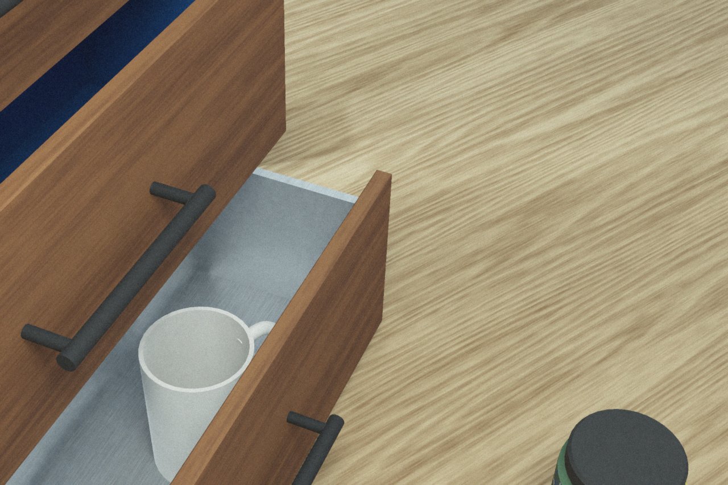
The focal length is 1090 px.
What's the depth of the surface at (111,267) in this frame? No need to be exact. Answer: 24 in.
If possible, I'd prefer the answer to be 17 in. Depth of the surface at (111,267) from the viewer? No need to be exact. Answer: Depth: 24 in.
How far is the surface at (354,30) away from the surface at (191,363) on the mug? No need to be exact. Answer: It comes to 23 in.
